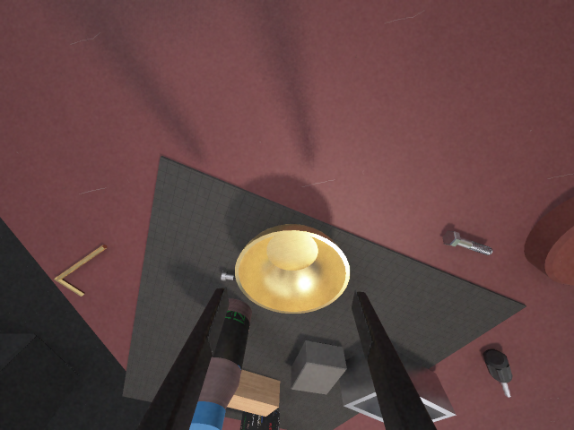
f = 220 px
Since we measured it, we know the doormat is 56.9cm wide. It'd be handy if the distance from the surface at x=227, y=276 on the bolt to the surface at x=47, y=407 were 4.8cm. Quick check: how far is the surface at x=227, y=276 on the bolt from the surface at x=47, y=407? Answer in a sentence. A string stretched from the surface at x=227, y=276 on the bolt to the surface at x=47, y=407 would measure 258.8cm.
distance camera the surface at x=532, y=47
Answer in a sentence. Measured from the camera, the surface at x=532, y=47 is 13.1cm away.
